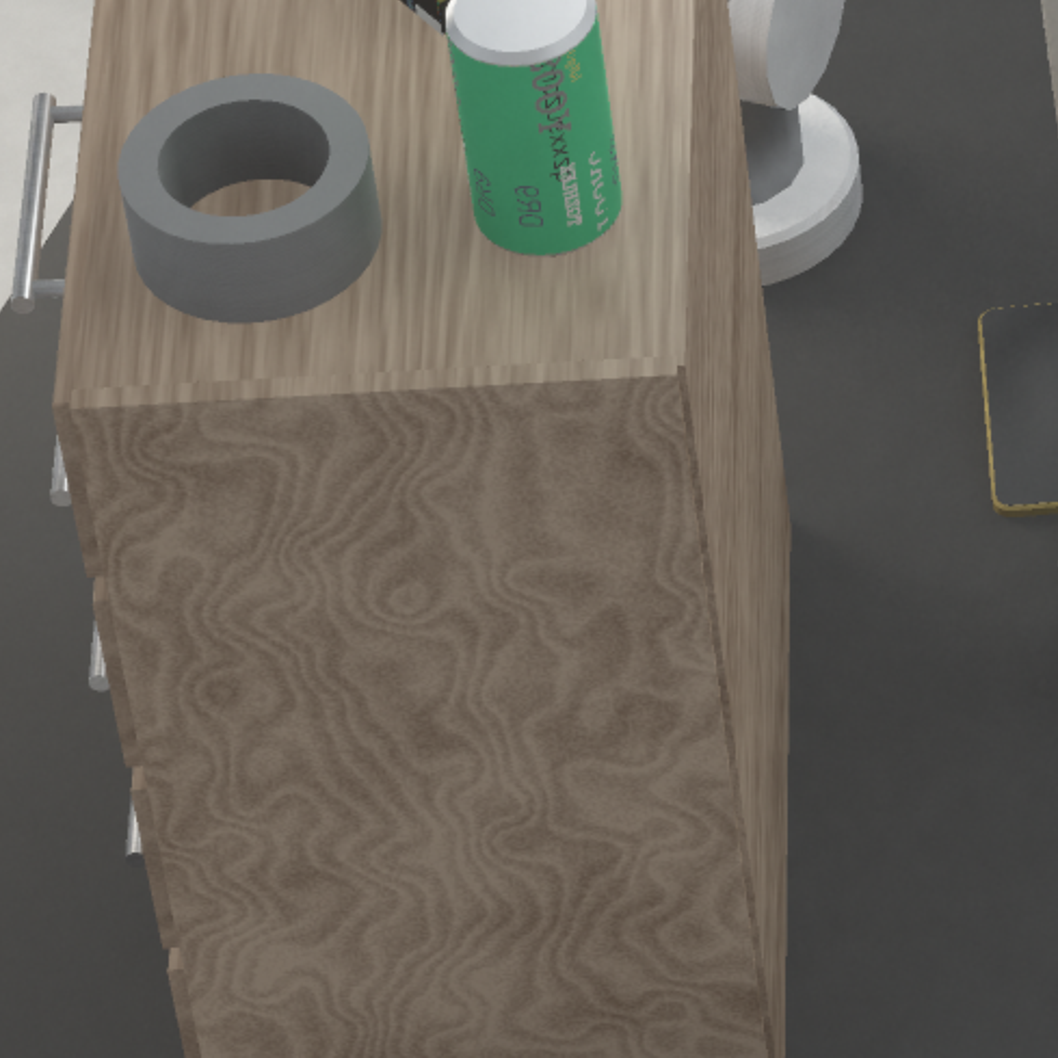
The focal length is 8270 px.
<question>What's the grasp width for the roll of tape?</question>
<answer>Roughly 11 centimetres.</answer>
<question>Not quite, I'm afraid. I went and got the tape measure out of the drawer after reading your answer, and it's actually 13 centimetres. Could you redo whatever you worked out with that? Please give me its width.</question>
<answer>It's 13 centimetres, as stated.</answer>
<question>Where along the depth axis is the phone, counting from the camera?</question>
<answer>The camera is 516 centimetres from the phone.</answer>
